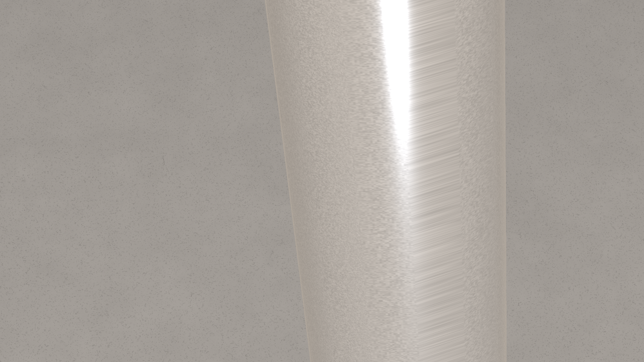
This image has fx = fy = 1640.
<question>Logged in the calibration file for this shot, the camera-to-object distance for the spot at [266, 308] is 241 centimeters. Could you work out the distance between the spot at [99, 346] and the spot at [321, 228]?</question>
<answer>171 centimeters</answer>
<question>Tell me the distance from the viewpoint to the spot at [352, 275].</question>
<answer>71 centimeters</answer>
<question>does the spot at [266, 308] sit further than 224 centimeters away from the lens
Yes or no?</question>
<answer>Yes</answer>
